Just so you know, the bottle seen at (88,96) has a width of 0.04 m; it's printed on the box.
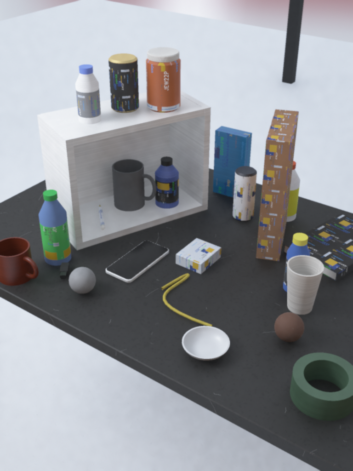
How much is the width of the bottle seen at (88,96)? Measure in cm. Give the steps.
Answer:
Physical span = 4.0 cm (your figure)
So the width is 4.0 cm.
